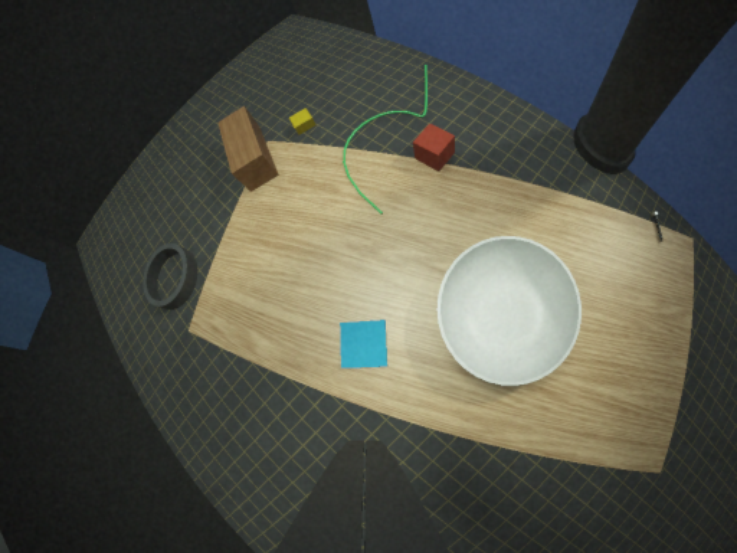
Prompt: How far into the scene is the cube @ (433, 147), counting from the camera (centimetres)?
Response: 35.5

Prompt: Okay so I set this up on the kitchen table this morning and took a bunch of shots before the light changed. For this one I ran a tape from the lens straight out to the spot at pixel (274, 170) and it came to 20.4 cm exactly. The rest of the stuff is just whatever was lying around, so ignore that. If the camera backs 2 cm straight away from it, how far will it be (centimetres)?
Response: 22.4

